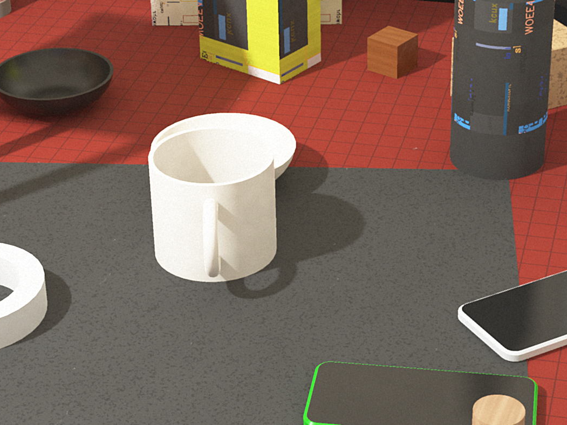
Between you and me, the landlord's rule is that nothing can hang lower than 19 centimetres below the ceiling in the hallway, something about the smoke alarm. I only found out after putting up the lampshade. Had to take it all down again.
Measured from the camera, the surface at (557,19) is 146.1 centimetres away.
